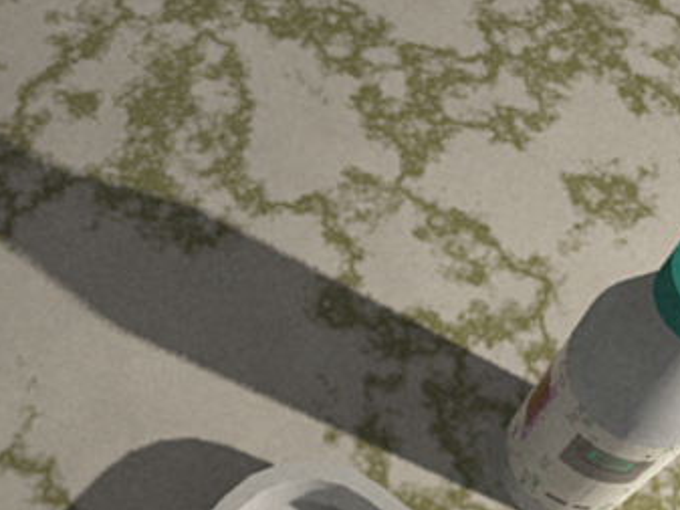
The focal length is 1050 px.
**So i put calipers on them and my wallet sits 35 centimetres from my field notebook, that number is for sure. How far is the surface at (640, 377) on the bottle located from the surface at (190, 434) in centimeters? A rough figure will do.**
About 17 centimetres.

